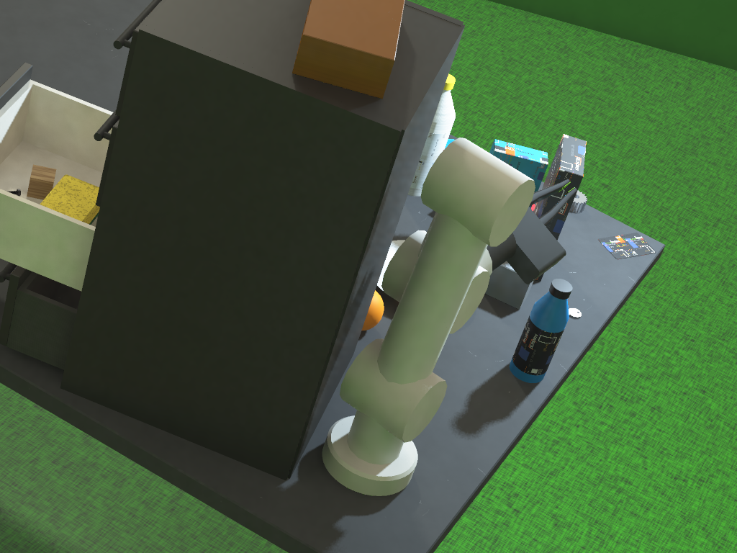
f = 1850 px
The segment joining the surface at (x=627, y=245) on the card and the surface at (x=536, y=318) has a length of 0.46 meters.
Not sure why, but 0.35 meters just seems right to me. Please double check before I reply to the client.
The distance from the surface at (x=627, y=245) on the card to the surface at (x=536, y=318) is 0.46 meters.
